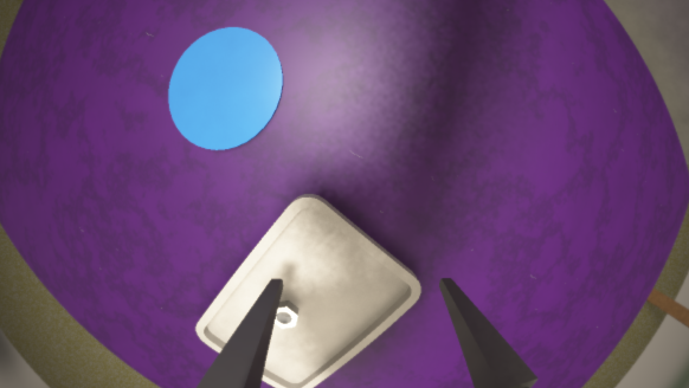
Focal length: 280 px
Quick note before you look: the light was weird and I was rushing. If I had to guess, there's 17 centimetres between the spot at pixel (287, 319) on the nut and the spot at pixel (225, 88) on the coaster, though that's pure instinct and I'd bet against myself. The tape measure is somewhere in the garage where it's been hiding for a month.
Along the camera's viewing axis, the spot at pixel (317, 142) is 19 centimetres out.
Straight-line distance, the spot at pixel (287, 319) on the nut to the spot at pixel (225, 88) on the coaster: 18 centimetres.
